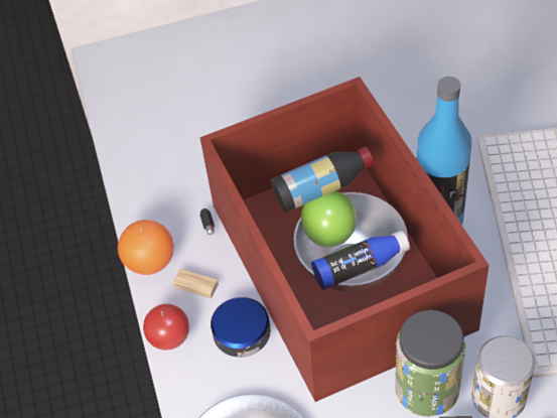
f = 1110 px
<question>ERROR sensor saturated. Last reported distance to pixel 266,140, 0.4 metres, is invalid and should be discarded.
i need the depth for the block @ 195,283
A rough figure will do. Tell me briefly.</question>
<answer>The camera is 1.7 metres from the block @ 195,283.</answer>
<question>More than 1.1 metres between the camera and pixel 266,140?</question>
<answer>Yes</answer>
